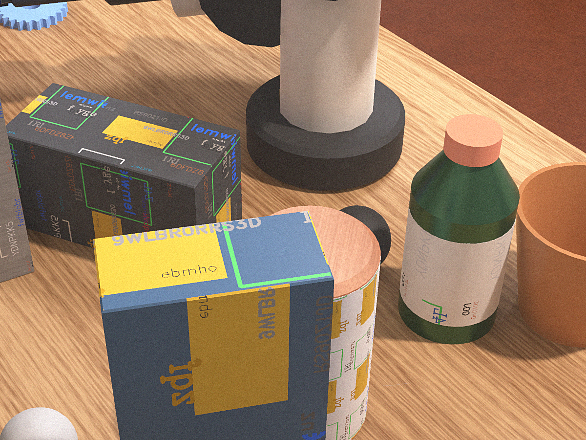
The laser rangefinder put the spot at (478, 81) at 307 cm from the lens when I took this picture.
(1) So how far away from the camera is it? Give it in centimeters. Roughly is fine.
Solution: 307 cm
